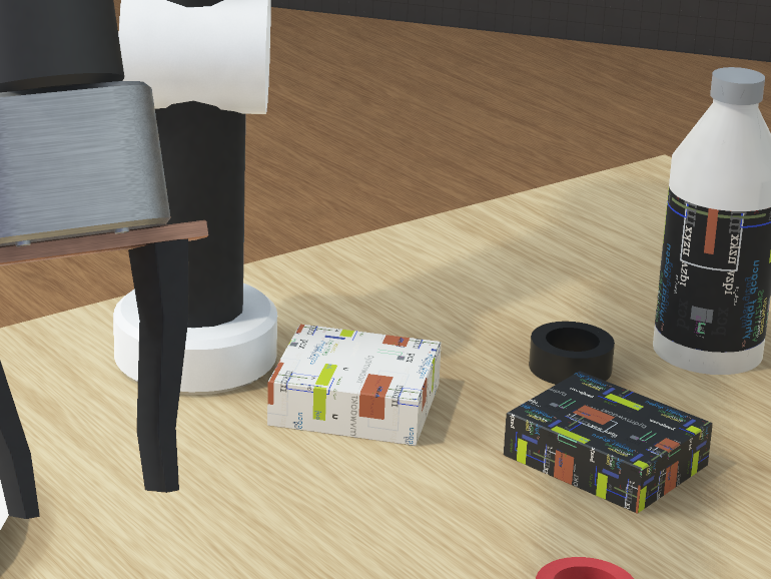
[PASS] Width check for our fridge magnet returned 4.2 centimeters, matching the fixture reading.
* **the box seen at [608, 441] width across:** 9.9 centimeters
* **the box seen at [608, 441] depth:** 101.4 centimeters
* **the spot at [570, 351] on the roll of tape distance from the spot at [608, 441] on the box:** 12.2 centimeters
